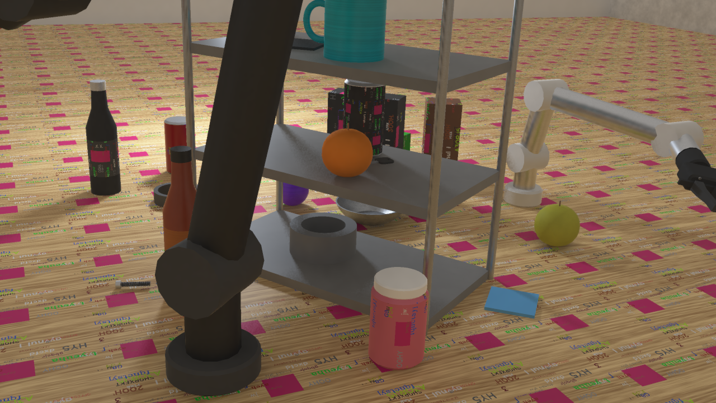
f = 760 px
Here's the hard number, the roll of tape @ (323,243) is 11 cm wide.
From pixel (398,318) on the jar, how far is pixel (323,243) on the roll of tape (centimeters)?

I get 31.1cm.

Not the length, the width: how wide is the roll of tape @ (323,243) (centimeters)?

From what you told me, 11cm.

